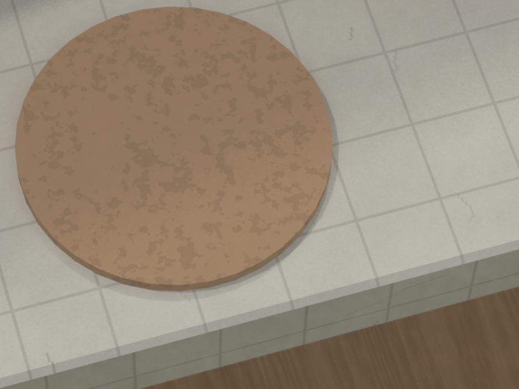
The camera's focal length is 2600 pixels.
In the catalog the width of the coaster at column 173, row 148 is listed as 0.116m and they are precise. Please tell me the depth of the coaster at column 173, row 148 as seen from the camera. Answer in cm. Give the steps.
True size ≈ 11.6 cm (given)
Endpoints: (15, 148), (331, 148)
Apparent size = 331 − 15 = 316 px
Distance = focal length × true size ÷ apparent size = 2600 × 11.6 ÷ 316 = 95.4 cm
